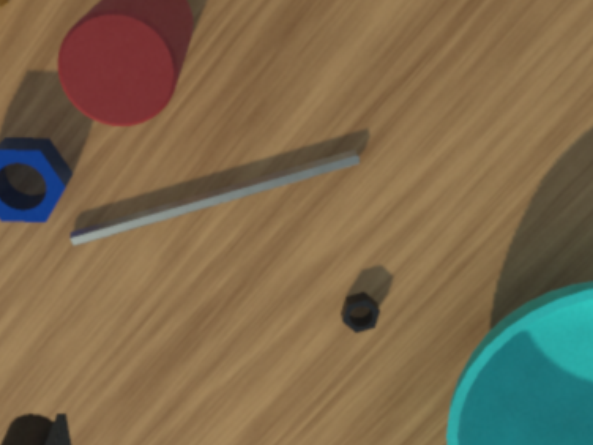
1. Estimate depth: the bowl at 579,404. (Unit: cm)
About 24.4 cm.
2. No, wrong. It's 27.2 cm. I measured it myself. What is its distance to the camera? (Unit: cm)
27.2 cm.
